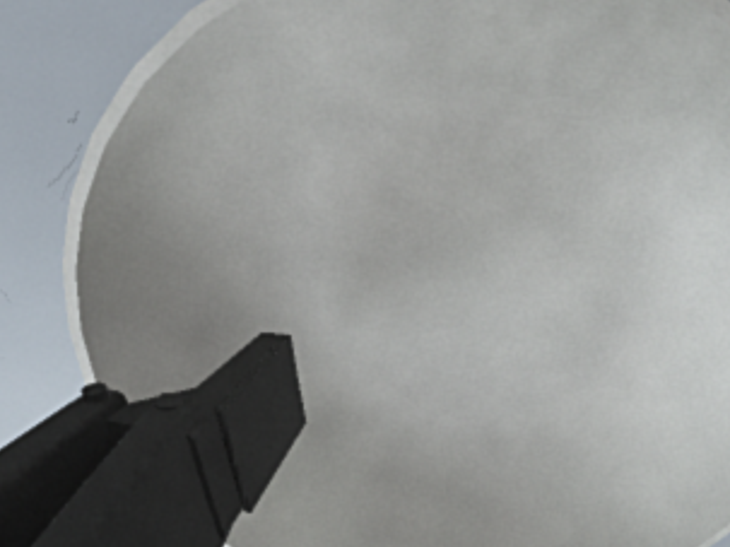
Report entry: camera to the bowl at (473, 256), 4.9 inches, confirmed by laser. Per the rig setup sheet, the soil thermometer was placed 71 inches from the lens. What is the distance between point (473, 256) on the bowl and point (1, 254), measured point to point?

~5 inches

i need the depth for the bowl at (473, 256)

4.9 inches

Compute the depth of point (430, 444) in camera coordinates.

~5.9 inches

